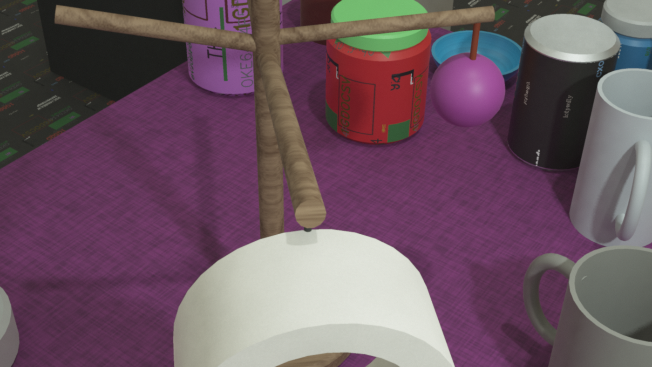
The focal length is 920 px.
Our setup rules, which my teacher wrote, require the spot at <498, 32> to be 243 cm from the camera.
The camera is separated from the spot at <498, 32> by 287 cm.
